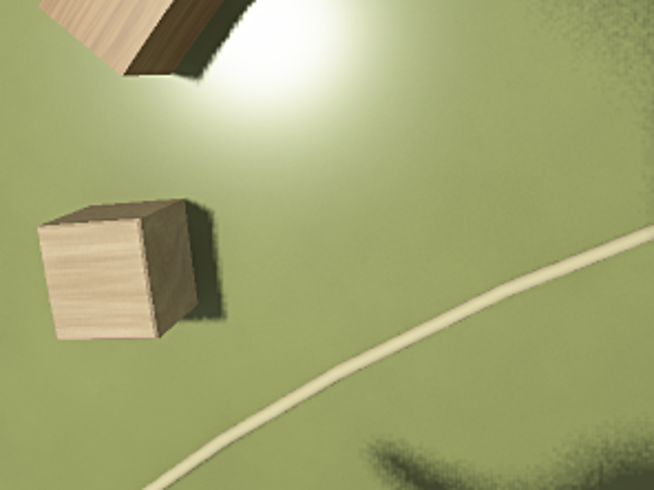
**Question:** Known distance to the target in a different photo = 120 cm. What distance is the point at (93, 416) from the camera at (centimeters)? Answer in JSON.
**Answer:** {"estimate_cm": 22.8}

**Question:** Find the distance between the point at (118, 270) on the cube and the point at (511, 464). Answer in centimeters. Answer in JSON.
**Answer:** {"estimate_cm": 12.4}

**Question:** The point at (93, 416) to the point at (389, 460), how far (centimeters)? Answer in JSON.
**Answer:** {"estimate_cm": 9.7}

